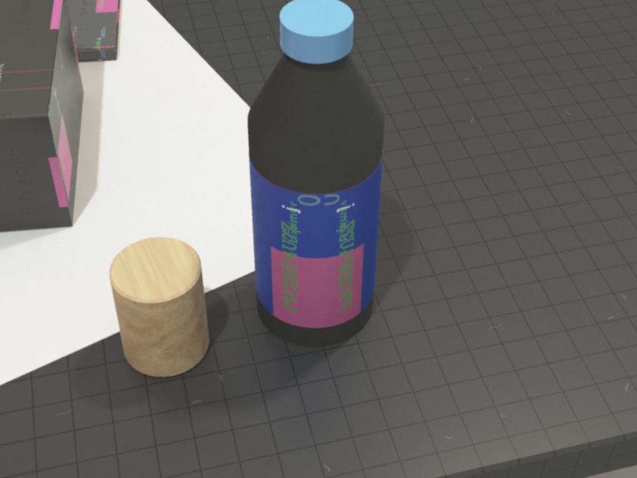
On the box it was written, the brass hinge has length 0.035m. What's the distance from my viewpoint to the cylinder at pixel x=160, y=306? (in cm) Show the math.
Real span: about 6.7 cm
Opposite edges: (151, 237), (167, 376)
Apparent span = sqrt((167 - 151)^2 + (376 - 237)^2) = 140 px
Focal length: about 1020 px
Depth = focal length * real span / apparent span = 1020 * 6.7 / 140 = 48.8 cm
